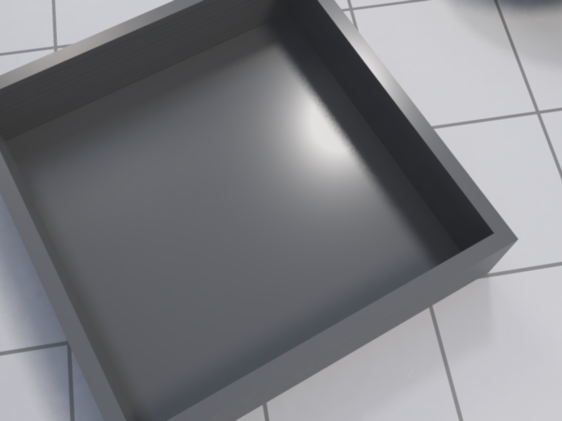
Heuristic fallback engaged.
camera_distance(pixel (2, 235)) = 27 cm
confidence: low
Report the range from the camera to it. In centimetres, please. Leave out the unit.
22.1
